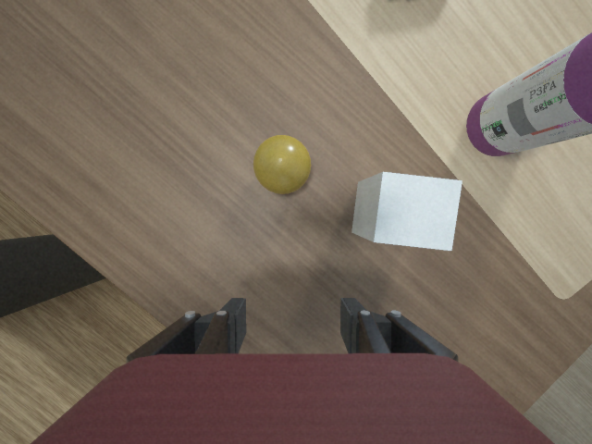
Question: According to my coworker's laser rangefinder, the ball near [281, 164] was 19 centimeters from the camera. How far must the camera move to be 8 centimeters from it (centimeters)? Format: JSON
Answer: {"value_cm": 11}

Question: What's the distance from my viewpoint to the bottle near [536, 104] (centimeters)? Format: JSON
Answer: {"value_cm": 16.9}

